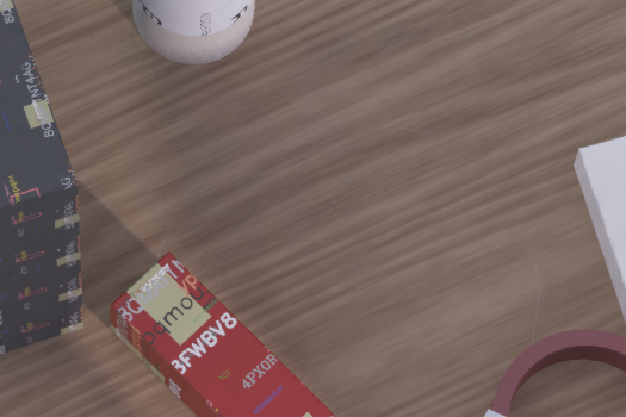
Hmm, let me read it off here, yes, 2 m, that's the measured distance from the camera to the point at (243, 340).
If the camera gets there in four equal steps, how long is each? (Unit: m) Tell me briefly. It works out to 0.5 m.
